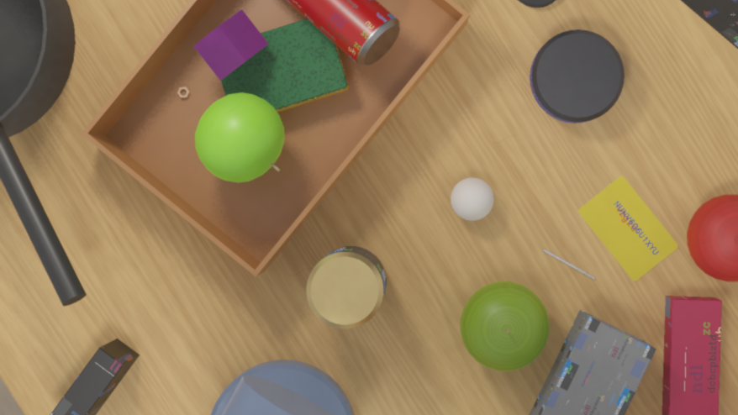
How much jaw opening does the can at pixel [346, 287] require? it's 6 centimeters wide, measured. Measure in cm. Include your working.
Real span = 6.0 cm (your figure)
There's nothing to calculate: the width is 6.0 cm.
